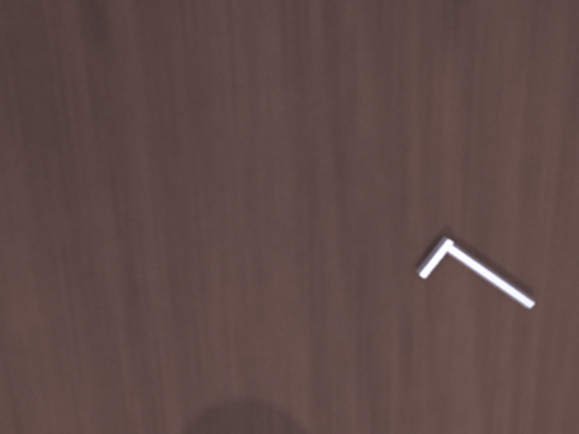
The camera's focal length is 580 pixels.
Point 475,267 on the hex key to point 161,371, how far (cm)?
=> 10.4 cm
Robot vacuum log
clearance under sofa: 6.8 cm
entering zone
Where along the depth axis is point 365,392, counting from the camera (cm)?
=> 18.7 cm
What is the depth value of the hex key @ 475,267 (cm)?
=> 17.3 cm
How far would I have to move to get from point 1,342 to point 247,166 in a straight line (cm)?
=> 9.9 cm
